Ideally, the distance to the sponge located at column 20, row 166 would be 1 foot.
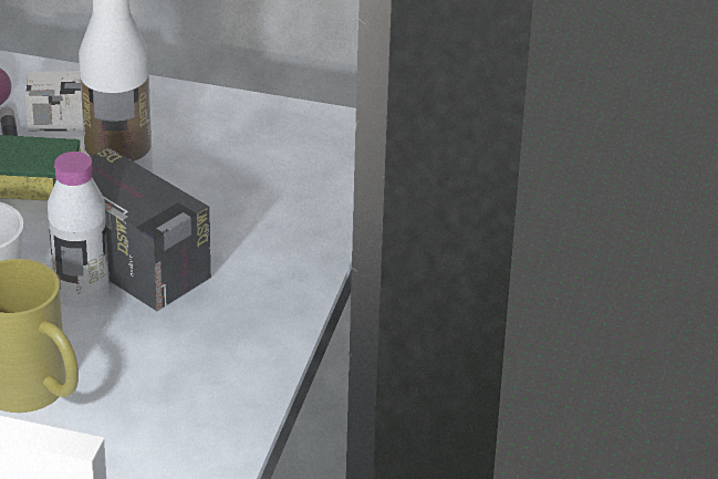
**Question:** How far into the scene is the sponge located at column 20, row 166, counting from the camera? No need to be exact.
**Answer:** 6 feet

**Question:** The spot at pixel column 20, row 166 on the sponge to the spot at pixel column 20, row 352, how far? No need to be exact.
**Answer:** 1 foot

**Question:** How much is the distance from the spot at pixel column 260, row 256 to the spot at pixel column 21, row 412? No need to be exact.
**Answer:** 1 foot

